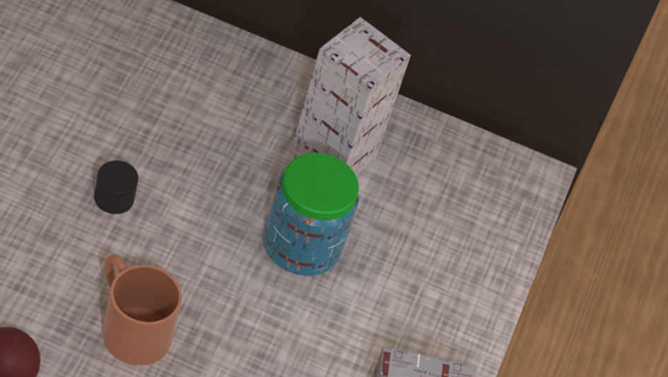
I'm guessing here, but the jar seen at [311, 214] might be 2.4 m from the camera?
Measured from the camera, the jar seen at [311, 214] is 2.1 m away.
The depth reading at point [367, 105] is 2.2 m.
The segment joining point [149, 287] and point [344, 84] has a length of 0.3 m.
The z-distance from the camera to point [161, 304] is 2.1 m.
